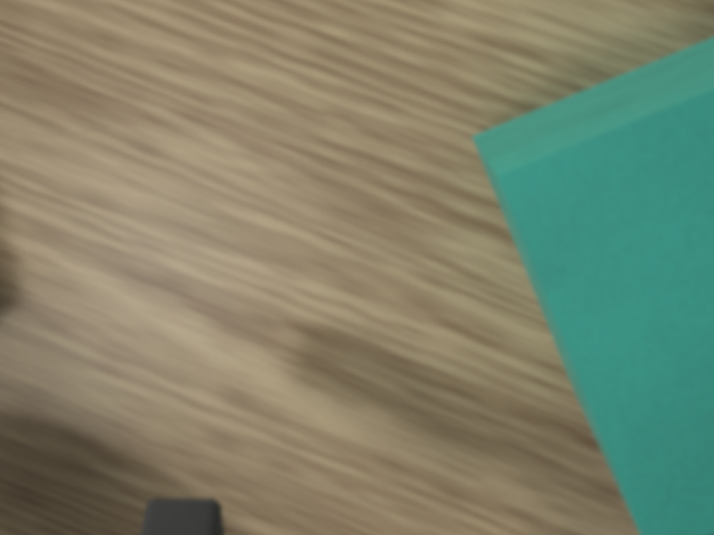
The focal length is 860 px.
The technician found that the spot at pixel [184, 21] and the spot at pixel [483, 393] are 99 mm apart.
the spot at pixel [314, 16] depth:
168 mm
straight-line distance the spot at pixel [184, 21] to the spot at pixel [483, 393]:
99 mm
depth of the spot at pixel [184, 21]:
170 mm
